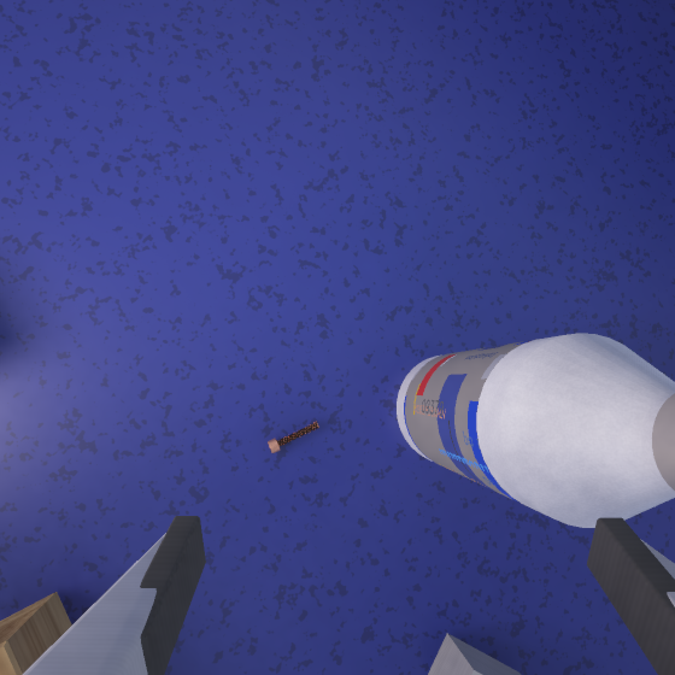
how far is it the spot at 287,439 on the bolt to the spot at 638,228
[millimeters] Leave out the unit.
287
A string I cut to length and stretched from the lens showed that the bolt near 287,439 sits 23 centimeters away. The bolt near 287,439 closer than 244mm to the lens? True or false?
True
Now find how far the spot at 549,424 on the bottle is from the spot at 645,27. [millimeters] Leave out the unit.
340
